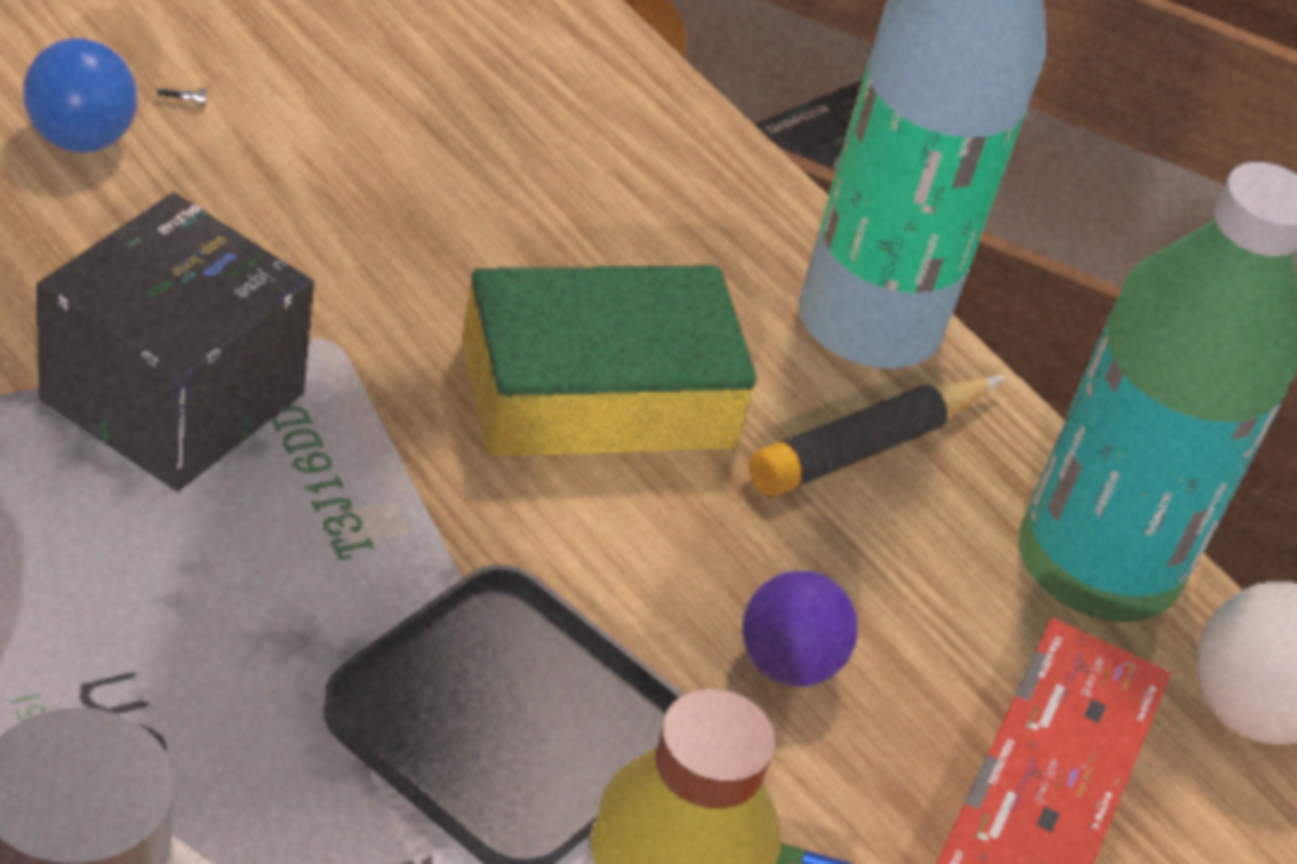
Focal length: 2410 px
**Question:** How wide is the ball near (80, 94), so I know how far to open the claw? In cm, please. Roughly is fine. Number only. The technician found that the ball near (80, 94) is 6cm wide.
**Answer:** 6

